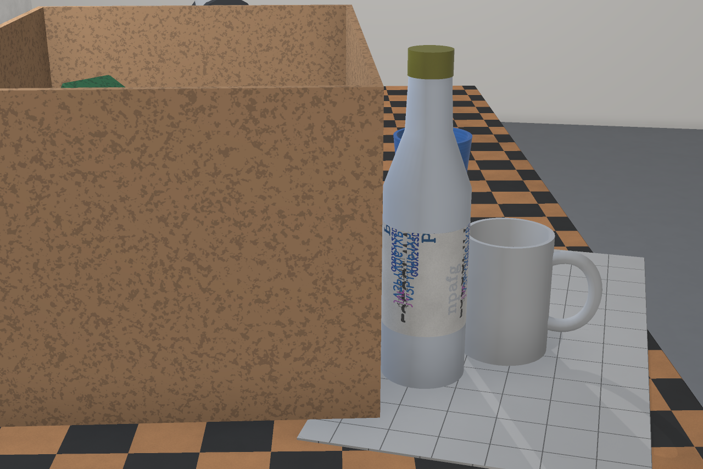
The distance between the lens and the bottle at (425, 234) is 24.9 in.
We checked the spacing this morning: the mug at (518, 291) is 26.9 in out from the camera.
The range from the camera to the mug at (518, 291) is 26.9 in.
